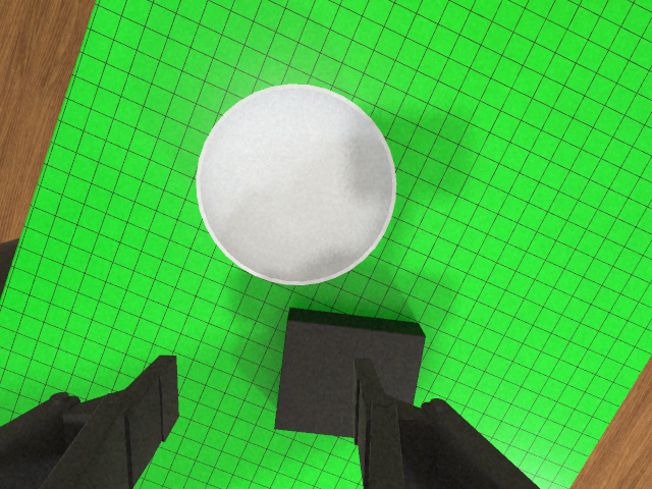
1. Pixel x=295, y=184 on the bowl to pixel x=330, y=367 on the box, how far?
The distance is about 154 mm.
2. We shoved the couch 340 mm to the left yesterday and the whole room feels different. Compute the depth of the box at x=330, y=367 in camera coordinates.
Depth: 388 mm.
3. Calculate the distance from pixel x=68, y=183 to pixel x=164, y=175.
Around 80 mm.
